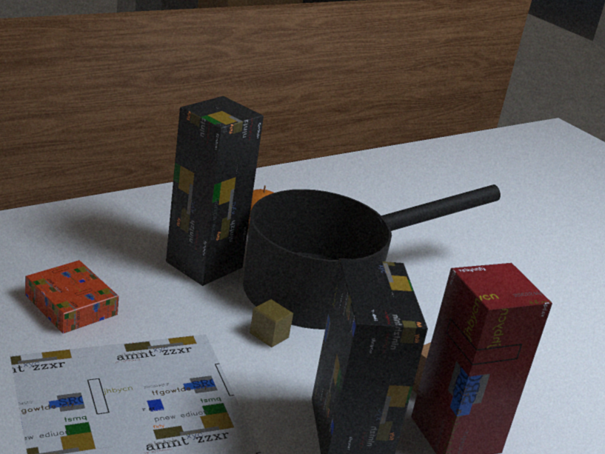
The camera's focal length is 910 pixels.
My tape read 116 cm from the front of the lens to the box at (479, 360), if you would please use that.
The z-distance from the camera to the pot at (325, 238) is 164 cm.
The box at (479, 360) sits 116 cm from the camera.
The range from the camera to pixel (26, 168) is 187 cm.
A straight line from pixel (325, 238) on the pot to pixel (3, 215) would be 58 cm long.
